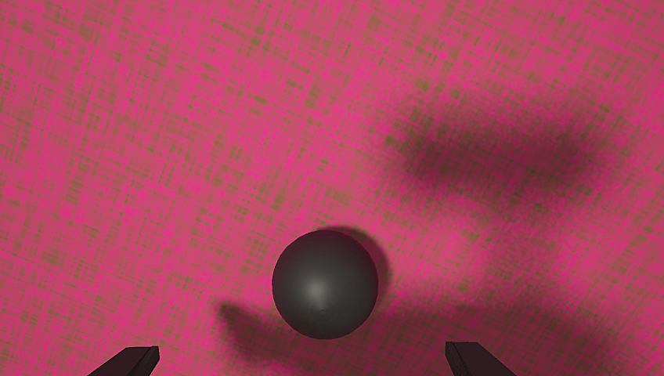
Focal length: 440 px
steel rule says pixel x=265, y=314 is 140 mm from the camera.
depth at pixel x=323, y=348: 143 mm
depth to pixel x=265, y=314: 140 mm
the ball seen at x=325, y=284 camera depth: 106 mm
